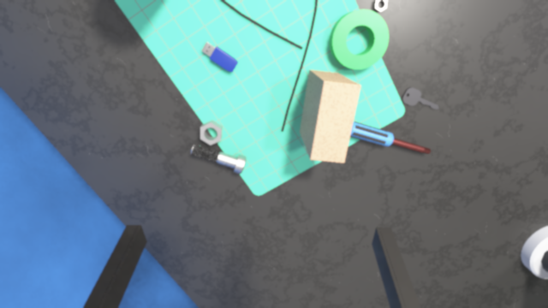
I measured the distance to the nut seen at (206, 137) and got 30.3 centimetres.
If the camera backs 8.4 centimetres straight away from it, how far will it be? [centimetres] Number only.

38.7

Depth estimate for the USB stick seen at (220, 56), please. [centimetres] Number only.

27.6

